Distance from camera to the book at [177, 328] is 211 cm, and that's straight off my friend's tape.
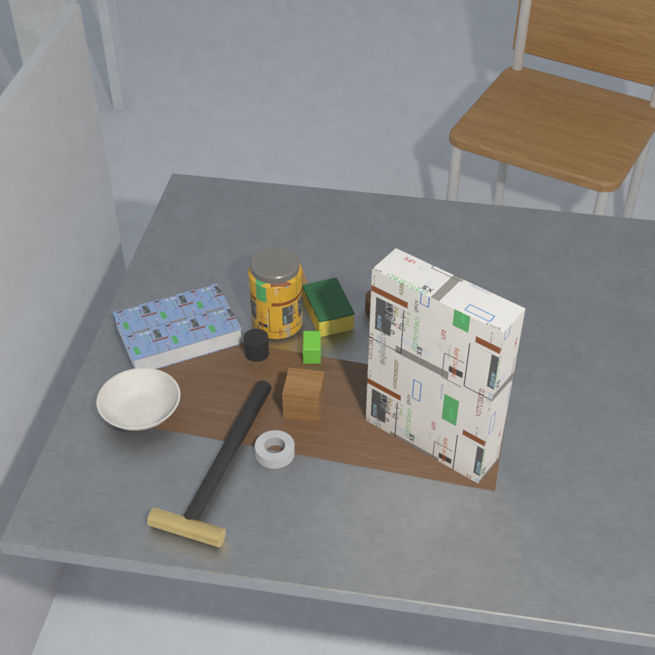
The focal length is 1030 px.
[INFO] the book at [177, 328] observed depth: 211 cm
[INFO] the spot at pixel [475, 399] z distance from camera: 174 cm
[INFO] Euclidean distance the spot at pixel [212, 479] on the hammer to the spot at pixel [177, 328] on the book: 39 cm
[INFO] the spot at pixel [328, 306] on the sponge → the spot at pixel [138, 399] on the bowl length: 43 cm
